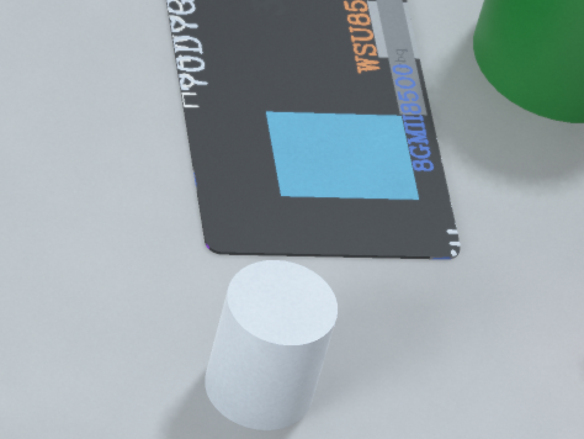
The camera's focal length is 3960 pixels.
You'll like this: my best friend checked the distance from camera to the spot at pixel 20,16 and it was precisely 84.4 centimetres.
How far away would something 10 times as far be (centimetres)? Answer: 844 centimetres
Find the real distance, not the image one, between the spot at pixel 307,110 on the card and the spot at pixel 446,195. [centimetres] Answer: 3.6 centimetres
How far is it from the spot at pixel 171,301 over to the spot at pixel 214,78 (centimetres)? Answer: 6.4 centimetres
